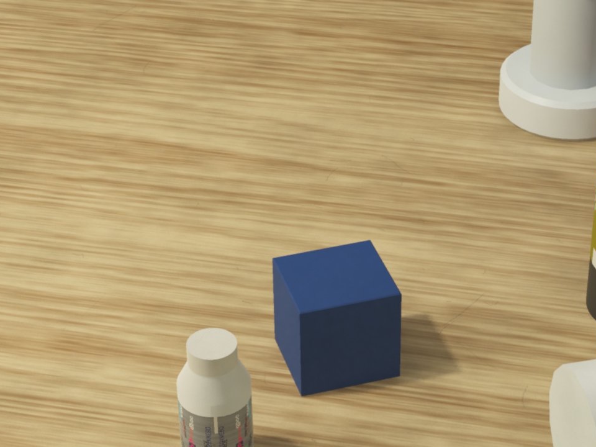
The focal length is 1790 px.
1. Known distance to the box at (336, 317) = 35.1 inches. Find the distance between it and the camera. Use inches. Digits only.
35.1
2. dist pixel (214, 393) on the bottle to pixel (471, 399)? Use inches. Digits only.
5.9
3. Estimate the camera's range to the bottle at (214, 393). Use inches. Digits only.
32.7
